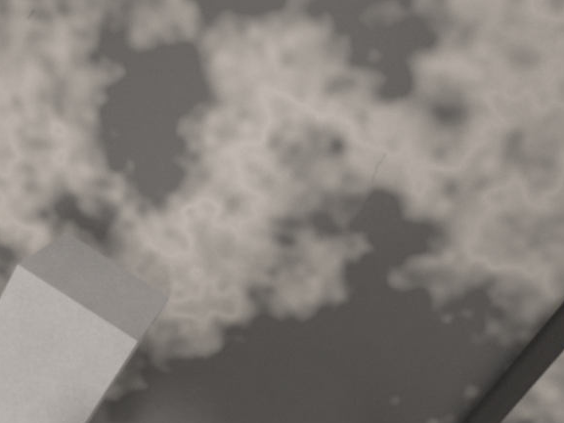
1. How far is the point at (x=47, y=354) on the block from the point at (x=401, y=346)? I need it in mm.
82
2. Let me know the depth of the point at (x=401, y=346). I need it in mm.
140
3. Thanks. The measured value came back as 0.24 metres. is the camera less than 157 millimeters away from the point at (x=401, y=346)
No
